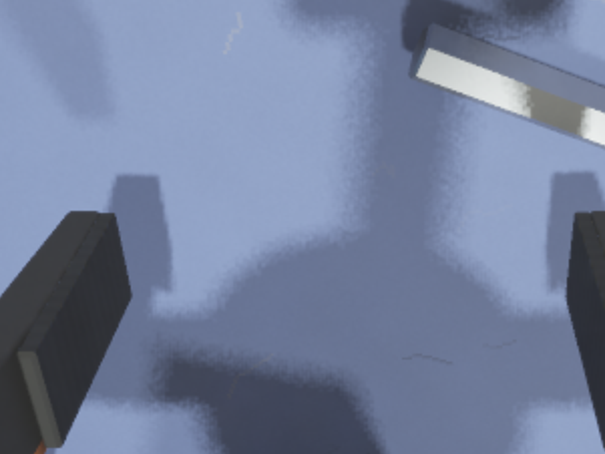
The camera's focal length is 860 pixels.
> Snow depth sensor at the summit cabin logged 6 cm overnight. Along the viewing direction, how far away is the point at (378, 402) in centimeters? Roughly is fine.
17
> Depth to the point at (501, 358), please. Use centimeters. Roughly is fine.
17
